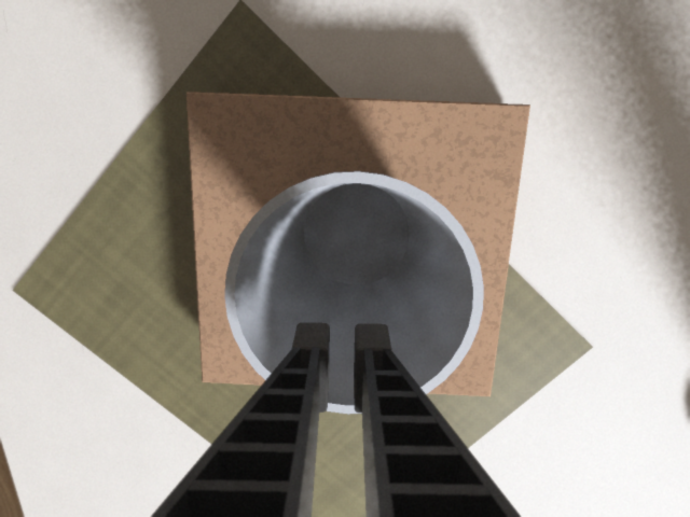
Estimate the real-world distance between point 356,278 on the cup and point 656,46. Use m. 0.182 meters
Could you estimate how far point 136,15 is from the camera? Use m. 0.241 meters
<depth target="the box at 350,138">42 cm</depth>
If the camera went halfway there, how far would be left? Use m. 0.21 meters
